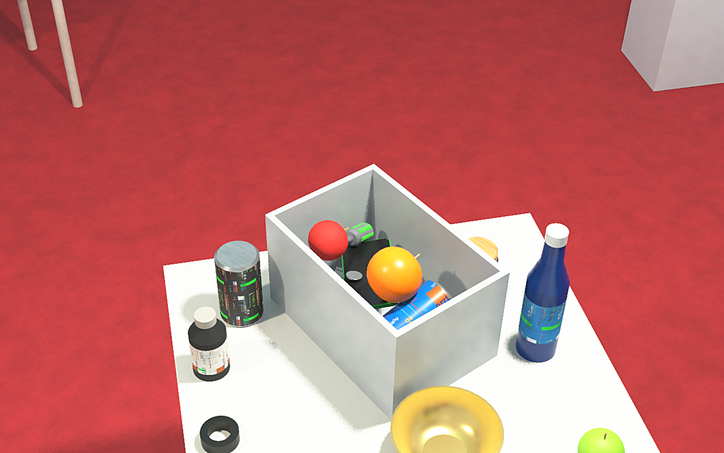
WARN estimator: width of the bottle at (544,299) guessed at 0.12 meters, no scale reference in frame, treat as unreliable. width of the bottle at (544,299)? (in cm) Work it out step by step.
Distance ≈ 141.5 cm
Edges: (525, 289), (567, 296)
Apparent span = √((567 − 525)² + (296 − 289)²) = 43 px
Focal length ≈ 1020 px
Actual span = distance × apparent span / focal length = 141.5 × 43 / 1020 = 6.0 cm
